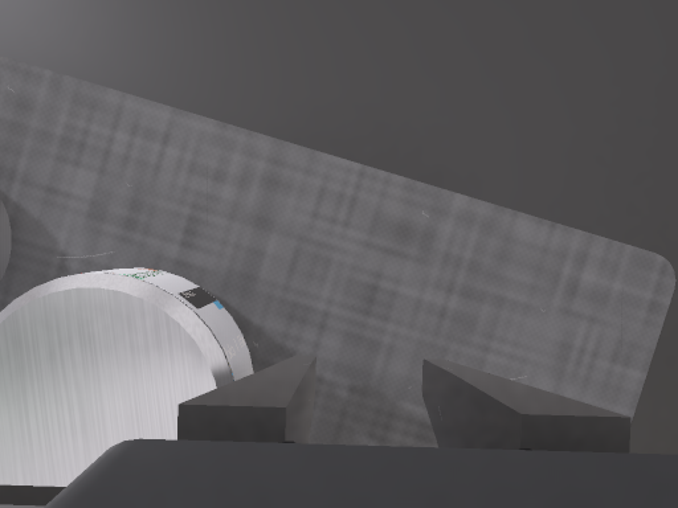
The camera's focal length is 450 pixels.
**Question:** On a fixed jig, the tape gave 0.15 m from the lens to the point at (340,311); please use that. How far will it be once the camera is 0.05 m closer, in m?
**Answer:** 0.1 m

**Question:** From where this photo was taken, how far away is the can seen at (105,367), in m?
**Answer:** 0.12 m

